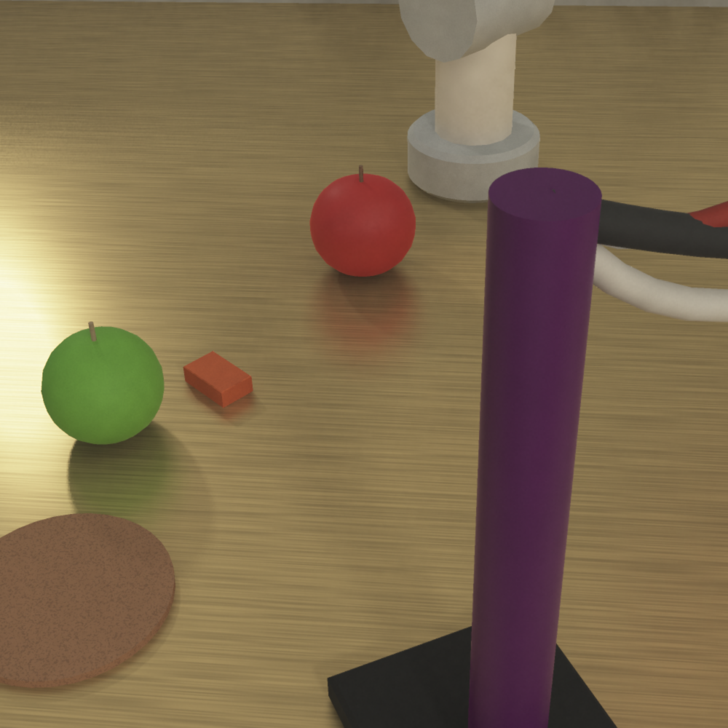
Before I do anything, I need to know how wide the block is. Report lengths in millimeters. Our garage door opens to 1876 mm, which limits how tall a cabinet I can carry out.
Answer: about 23 mm
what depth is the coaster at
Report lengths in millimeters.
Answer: about 512 mm
